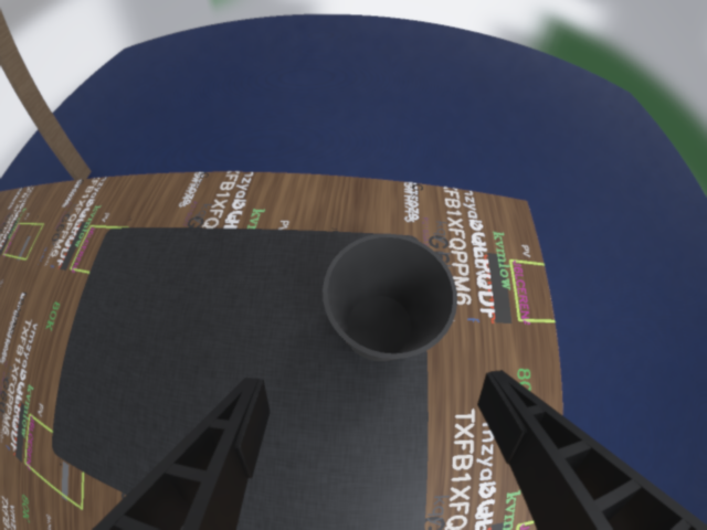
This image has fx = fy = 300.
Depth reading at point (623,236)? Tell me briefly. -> Somewhere near 144.3 centimetres.
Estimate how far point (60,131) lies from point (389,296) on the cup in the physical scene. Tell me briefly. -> Roughly 241.1 centimetres.
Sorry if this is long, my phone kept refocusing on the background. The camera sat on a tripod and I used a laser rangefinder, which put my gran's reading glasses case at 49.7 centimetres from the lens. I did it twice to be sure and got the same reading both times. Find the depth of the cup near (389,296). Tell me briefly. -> Approximately 25.9 centimetres.
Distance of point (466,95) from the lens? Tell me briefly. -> Approximately 206.5 centimetres.
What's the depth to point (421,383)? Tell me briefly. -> About 22.8 centimetres.
